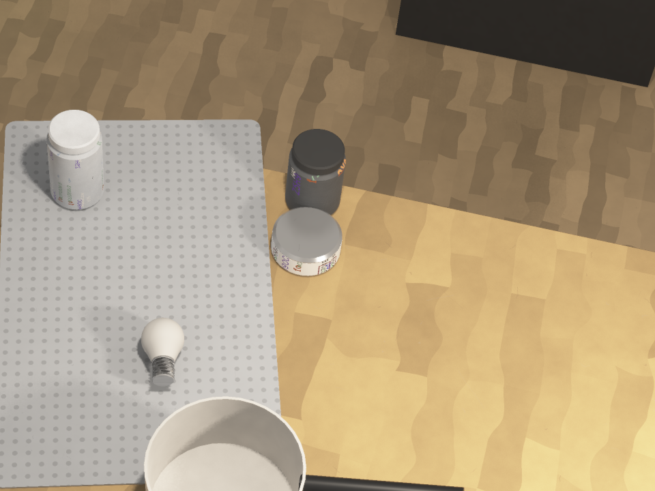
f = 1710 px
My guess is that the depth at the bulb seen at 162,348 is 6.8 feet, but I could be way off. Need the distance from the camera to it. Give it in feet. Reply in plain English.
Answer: Roughly 6.4 feet.
